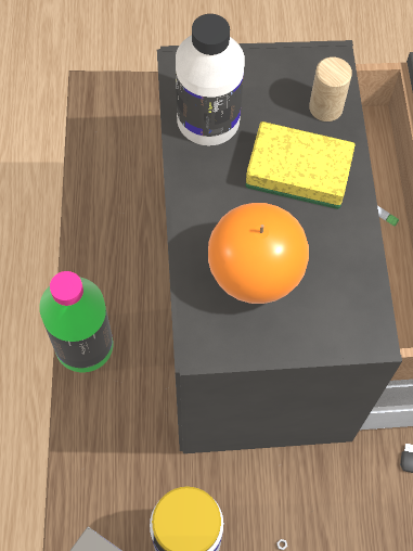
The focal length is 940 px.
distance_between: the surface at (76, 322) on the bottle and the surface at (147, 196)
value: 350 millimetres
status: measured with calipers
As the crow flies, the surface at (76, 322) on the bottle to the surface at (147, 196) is 350 millimetres.
